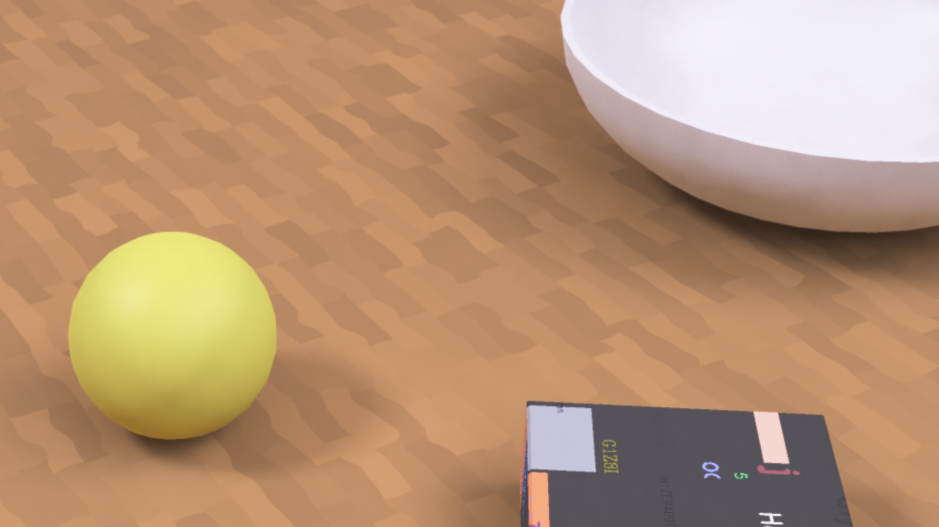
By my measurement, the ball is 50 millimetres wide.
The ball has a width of 50 millimetres.
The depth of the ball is 394 millimetres.
